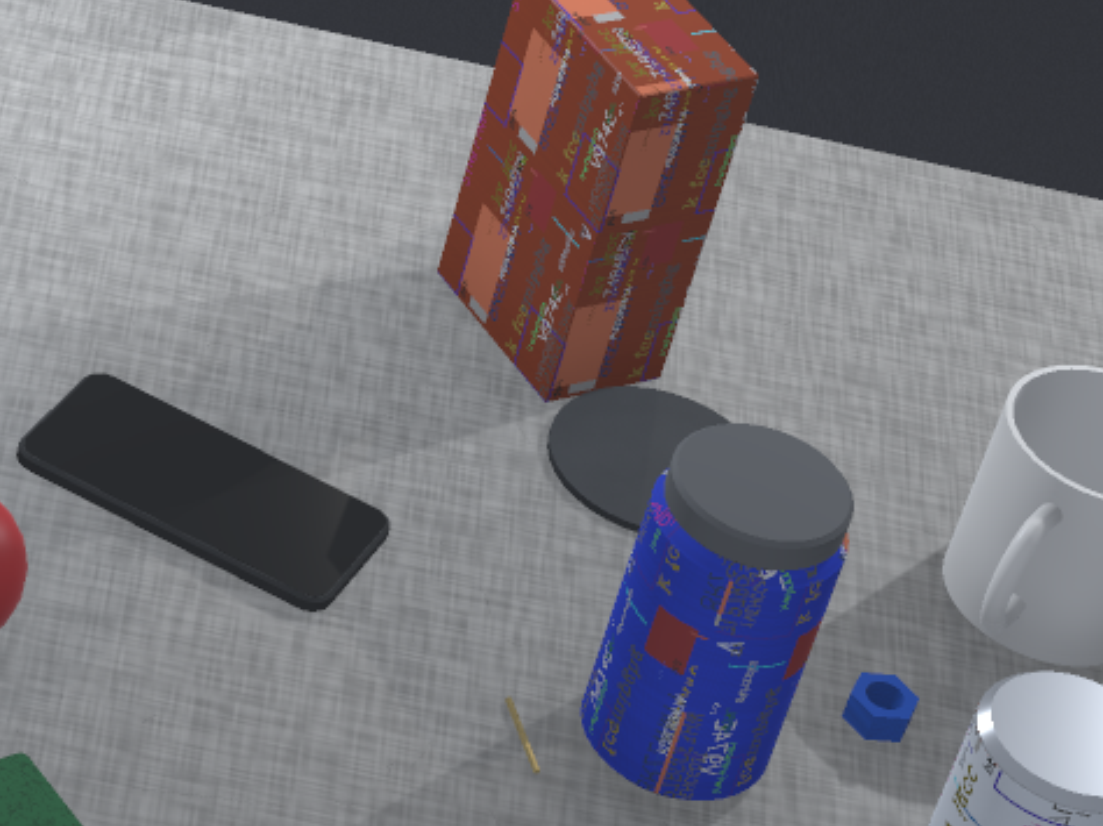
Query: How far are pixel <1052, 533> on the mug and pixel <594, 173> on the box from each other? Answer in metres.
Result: ~0.24 m
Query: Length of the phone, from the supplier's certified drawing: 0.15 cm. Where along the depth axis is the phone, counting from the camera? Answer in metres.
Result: ~1.76 m
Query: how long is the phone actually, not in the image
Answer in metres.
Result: About 0.15 m, going by the photo. Is 0.15 cm a typo?
